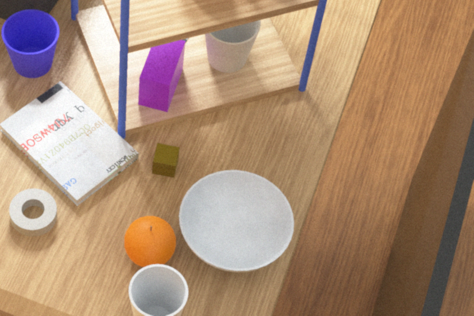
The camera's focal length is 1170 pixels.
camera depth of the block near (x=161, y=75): 1.69 meters.
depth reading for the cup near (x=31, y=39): 1.8 meters.
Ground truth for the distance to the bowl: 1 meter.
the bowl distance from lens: 1 meter.
